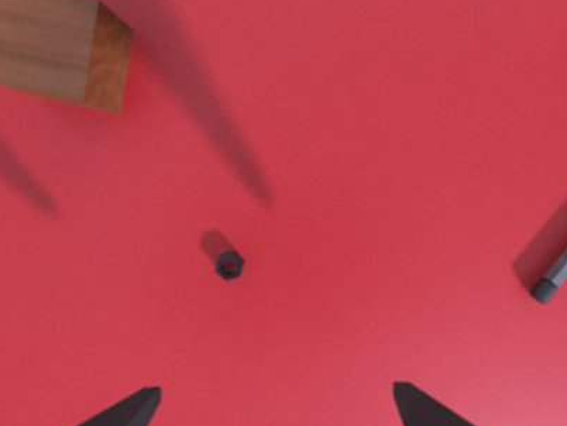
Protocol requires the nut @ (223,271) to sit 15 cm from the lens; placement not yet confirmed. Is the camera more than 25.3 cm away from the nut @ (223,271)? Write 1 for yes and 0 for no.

0

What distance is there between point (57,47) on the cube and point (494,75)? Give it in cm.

15 cm

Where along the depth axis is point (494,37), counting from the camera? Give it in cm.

17.3 cm

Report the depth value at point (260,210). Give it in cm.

18.1 cm

